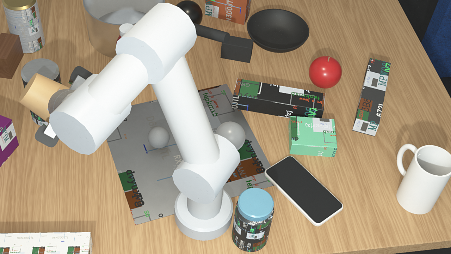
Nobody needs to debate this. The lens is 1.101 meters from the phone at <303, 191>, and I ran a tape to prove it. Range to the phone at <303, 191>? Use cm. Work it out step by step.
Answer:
Depth ≈ 110.1 cm (from the question)
There's nothing to calculate: the depth is 110.1 cm.
